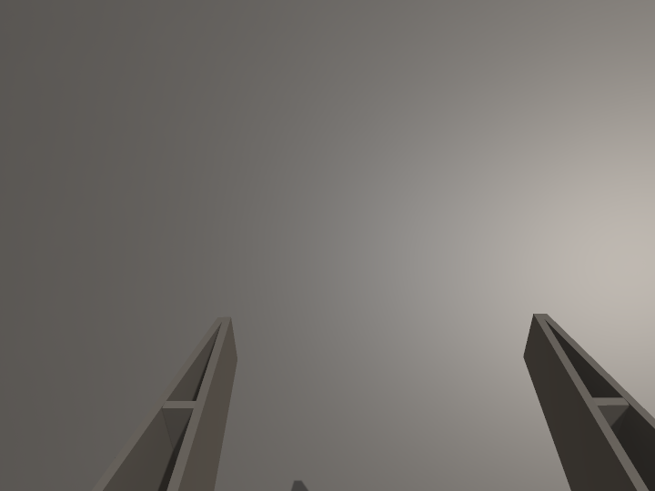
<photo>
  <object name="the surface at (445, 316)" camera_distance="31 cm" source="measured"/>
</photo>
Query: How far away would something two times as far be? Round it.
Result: That comes to 62 cm.
